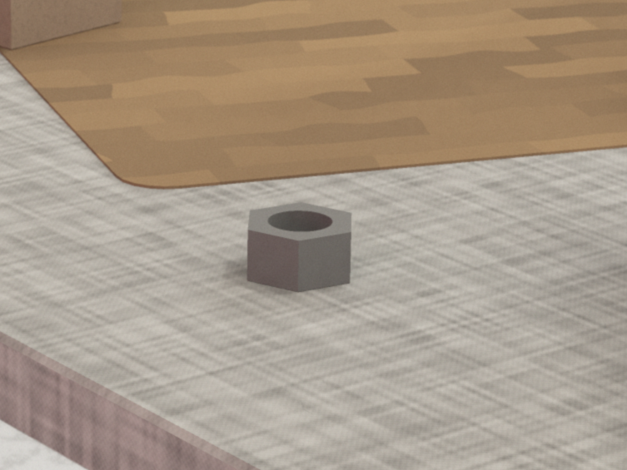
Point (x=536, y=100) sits 1171mm from the camera.
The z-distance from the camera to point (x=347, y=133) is 1127mm.
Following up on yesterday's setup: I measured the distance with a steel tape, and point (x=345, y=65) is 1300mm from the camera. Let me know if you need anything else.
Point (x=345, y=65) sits 1300mm from the camera.
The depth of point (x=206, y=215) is 1121mm.
